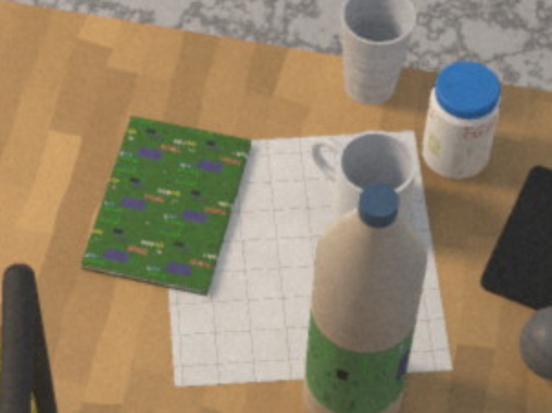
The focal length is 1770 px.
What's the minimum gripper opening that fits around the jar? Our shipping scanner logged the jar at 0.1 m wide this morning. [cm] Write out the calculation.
Real span ≈ 10.0 cm (from the question)
No estimate is needed, so the answer is 10.0 cm.
